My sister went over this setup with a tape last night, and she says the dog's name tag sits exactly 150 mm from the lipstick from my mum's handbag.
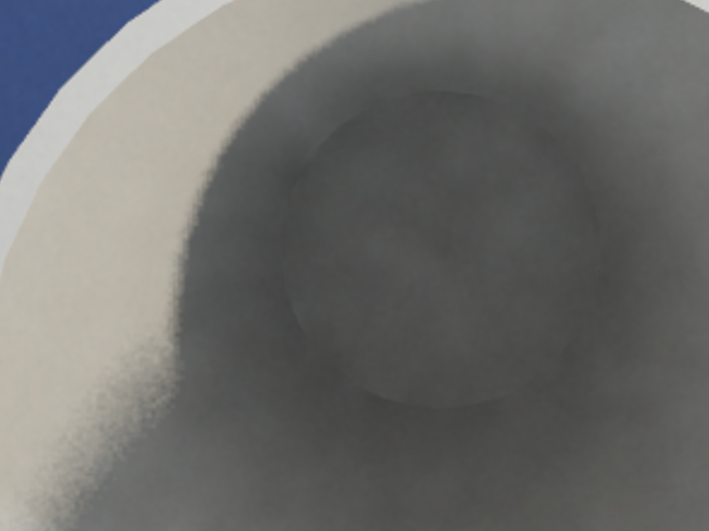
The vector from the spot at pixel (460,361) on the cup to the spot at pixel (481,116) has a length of 41 mm.
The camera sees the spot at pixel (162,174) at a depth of 121 mm.
